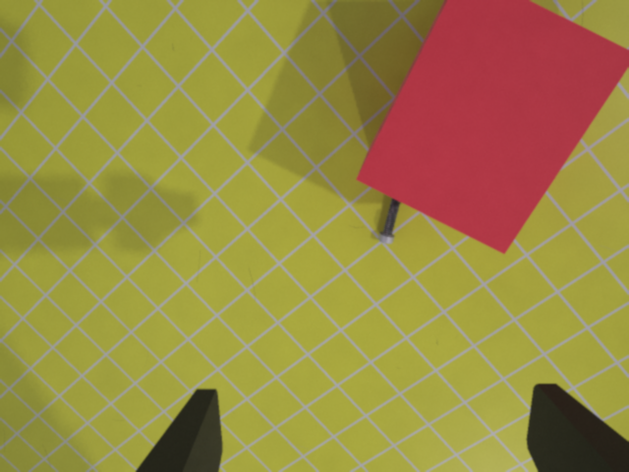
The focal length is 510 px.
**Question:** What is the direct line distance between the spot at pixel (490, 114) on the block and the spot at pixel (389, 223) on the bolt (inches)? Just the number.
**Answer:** 3.8

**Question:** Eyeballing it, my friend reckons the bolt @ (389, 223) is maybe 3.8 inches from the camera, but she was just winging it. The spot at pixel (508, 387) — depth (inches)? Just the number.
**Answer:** 10.9

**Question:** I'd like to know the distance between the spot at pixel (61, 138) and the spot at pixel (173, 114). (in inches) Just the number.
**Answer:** 2.6

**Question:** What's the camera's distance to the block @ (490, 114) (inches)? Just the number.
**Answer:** 6.5

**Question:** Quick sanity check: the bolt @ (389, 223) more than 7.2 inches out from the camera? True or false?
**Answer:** True

